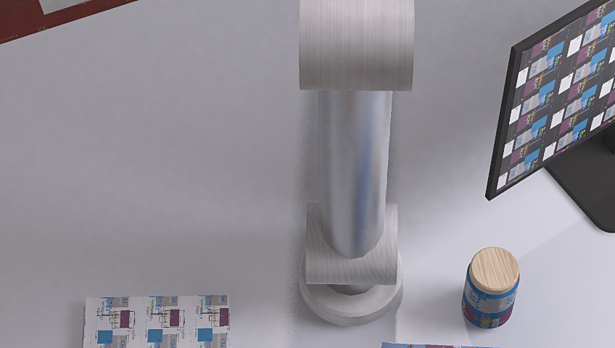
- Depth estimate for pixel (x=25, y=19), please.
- 2.88 m
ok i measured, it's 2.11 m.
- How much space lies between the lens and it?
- 2.11 m
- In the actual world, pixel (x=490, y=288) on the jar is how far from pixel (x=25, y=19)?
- 1.02 m
